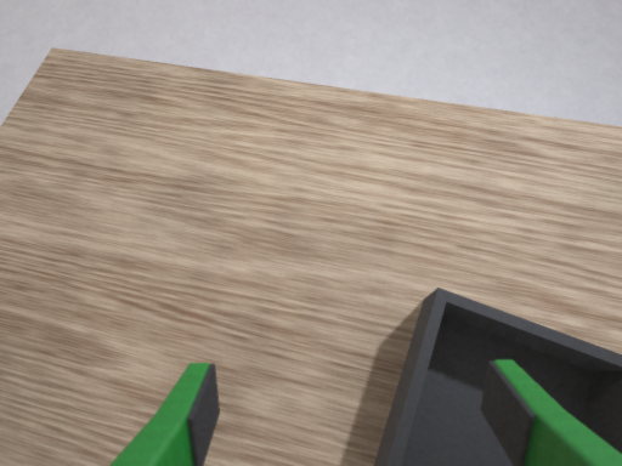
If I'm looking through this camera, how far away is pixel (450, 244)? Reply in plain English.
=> The distance from the camera to pixel (450, 244) is 187 millimeters.
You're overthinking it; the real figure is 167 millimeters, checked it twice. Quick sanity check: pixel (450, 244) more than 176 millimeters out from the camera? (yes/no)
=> no
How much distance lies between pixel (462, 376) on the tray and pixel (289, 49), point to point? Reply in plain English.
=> Between pixel (462, 376) on the tray and pixel (289, 49), the distance is 1272 millimeters.
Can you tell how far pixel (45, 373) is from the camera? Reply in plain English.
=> Pixel (45, 373) has a depth from the camera of 156 millimeters.
